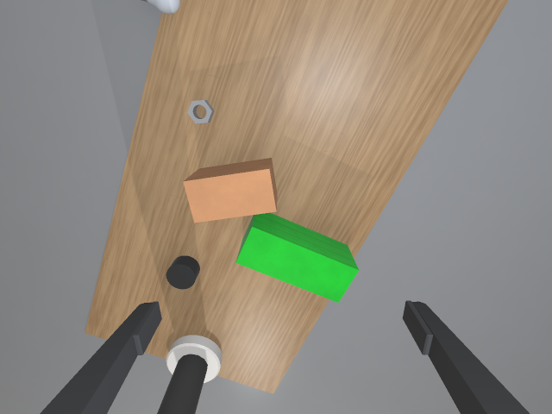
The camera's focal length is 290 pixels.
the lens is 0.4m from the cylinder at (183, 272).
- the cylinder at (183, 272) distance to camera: 0.4m
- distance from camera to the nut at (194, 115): 0.34m
